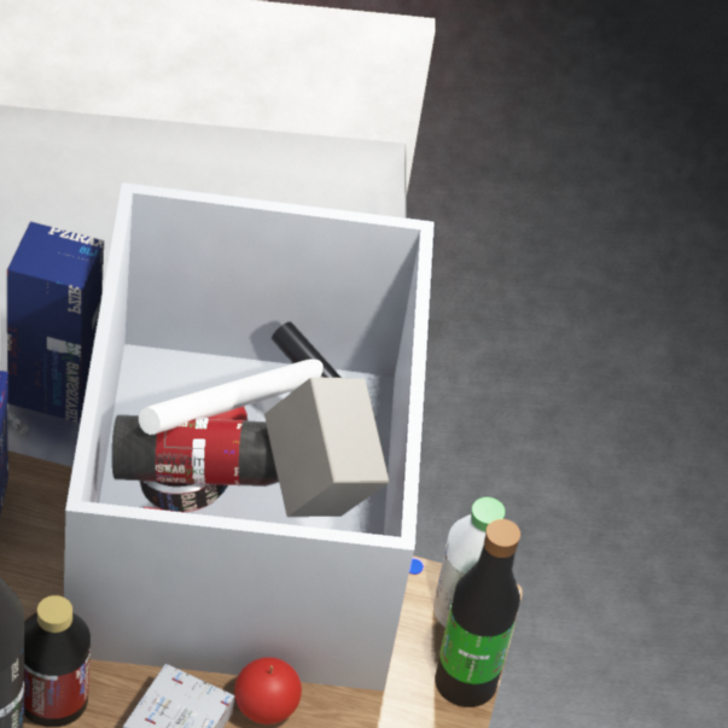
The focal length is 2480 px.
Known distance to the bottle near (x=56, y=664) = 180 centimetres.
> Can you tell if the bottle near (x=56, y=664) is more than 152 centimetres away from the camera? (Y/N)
Y.
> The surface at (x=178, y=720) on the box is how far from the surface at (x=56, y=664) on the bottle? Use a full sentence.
Measured in 3D, the distance from the surface at (x=56, y=664) on the bottle to the surface at (x=178, y=720) on the box is 11 centimetres.
